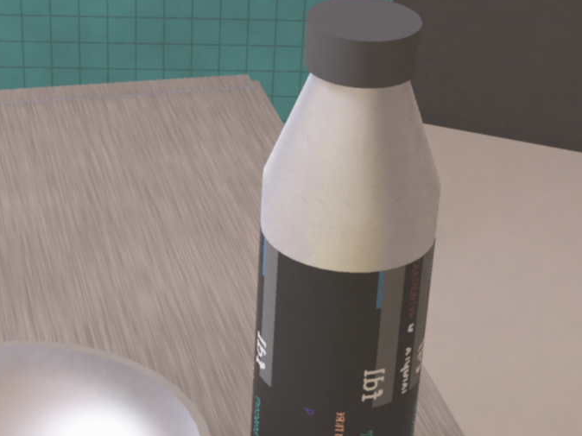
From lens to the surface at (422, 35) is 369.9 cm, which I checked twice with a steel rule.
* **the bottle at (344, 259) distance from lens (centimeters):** 40.6
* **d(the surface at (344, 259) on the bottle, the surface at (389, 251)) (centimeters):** 1.2
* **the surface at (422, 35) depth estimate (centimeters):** 369.9
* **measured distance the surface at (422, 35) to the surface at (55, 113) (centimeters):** 306.3
